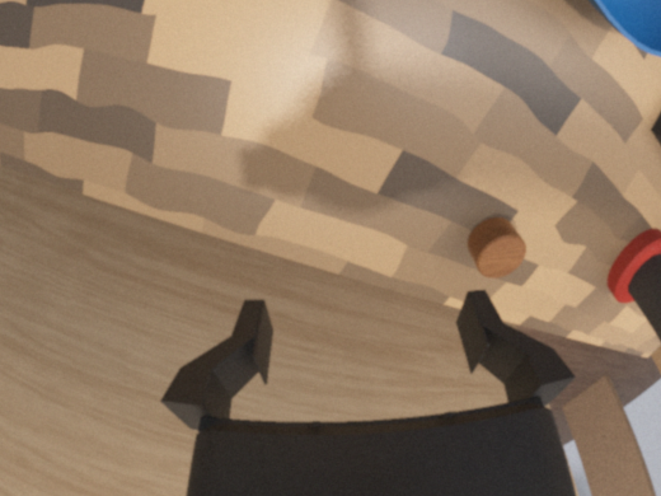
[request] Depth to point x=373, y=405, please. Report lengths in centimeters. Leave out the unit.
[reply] 46.9
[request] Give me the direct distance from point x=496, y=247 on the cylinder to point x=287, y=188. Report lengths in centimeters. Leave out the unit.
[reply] 14.1
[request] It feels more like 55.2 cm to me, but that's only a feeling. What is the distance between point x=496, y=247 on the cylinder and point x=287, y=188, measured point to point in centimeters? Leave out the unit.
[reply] 14.1
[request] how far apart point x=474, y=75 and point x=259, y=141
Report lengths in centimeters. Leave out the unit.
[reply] 12.8
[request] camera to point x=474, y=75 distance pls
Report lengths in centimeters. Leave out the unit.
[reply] 15.4
